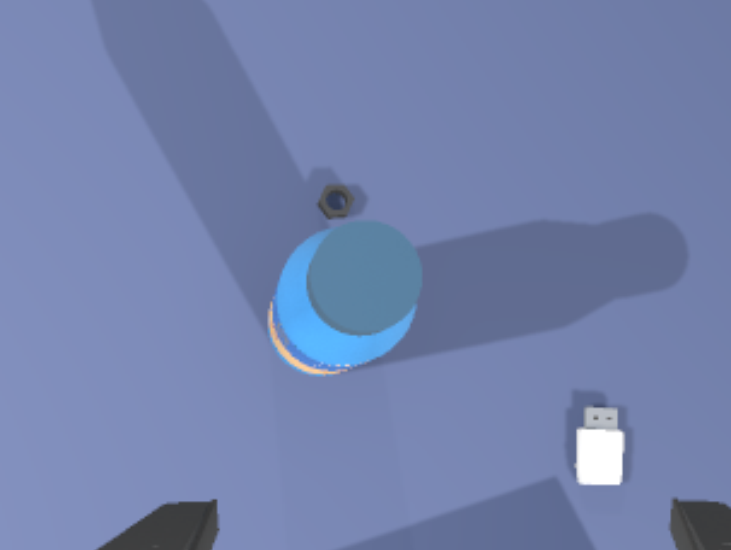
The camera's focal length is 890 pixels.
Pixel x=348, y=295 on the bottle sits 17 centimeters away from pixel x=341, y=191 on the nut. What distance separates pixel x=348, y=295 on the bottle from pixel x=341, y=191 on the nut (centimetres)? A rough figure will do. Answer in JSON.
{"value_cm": 17}
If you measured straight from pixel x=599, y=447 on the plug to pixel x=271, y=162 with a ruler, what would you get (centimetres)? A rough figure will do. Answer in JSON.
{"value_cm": 22}
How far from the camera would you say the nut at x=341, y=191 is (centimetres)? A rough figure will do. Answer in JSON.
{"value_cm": 46}
